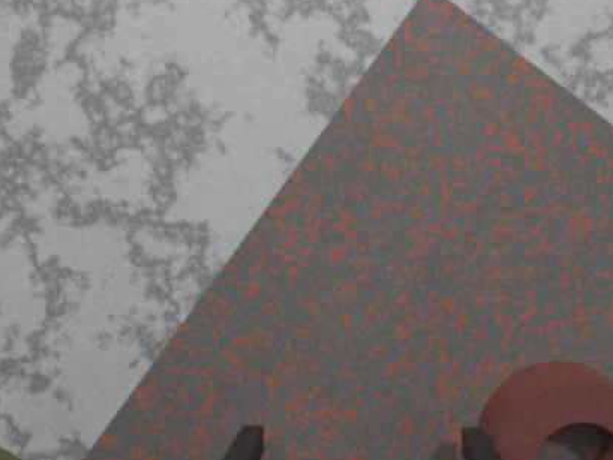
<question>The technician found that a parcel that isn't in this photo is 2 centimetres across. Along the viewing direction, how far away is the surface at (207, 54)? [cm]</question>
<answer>roughly 16.7 cm</answer>
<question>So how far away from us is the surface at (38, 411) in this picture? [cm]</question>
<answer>roughly 18.4 cm</answer>
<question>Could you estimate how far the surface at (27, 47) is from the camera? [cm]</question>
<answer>roughly 17.4 cm</answer>
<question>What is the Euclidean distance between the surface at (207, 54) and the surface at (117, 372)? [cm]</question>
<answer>roughly 12.1 cm</answer>
